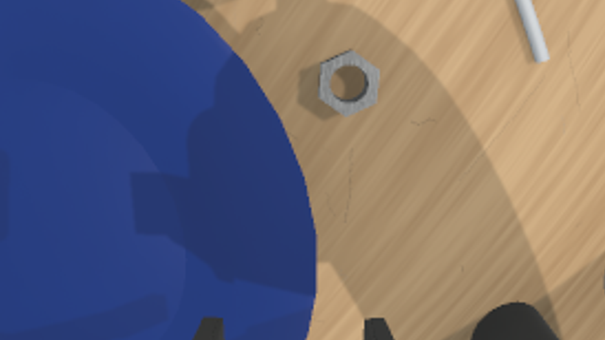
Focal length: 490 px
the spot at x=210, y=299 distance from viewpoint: 18.2cm.
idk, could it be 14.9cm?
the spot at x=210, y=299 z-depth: 18.2cm.
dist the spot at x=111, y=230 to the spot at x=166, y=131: 4.8cm.
